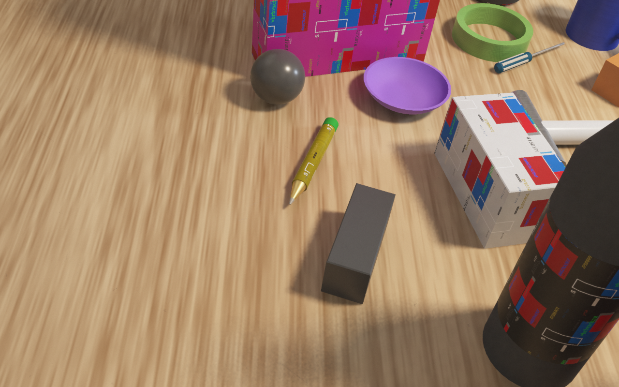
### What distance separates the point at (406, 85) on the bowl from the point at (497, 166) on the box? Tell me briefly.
It comes to 21.4 cm.

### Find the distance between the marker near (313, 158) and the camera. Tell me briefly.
63.2 cm or so.

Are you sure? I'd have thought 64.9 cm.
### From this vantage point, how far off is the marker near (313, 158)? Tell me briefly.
63.2 cm from the camera.

